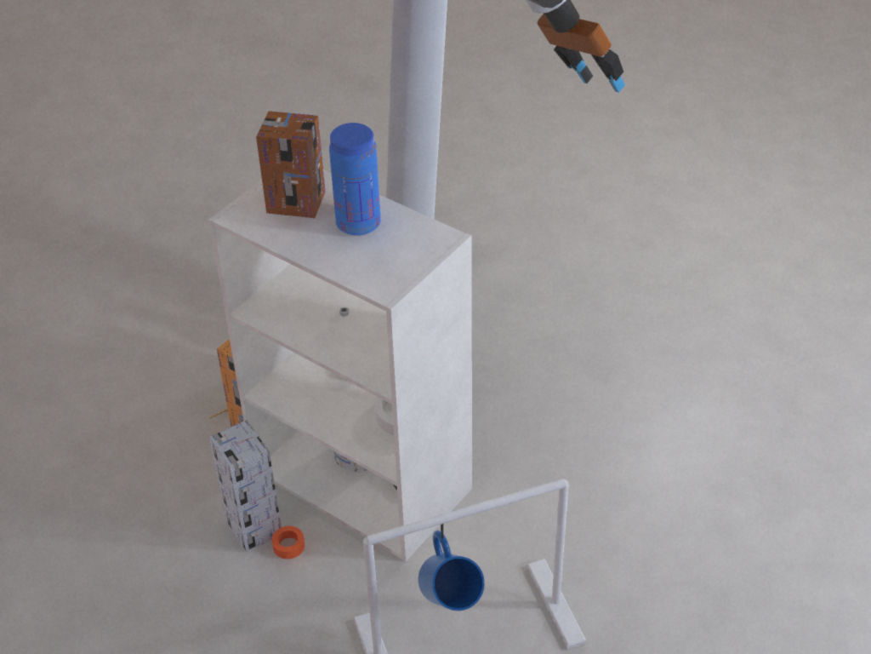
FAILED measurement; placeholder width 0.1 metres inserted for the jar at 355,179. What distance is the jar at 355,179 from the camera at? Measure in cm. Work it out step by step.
Real size ≈ 6.2 cm
Edges: (332, 180), (377, 177)
Size in pixels = √((377 - 332)² + (180 - 177)²) = 45 px
Focal length ≈ 1360 px
Depth = focal length · real size / size in pixels = 1360 · 6.2 / 45 = 187.4 cm
